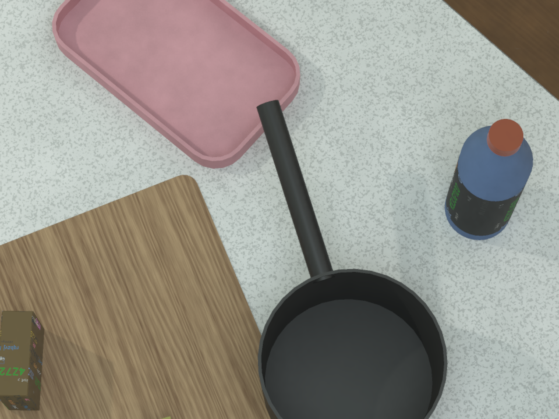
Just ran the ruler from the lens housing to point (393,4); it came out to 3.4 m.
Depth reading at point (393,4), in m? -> 3.4 m from the camera.
